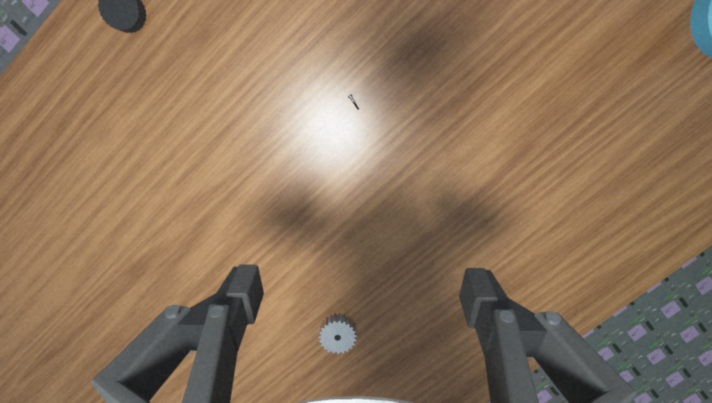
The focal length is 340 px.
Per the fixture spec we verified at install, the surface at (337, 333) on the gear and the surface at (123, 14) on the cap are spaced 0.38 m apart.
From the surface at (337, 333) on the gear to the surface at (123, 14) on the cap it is 0.38 m.
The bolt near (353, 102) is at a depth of 0.34 m.
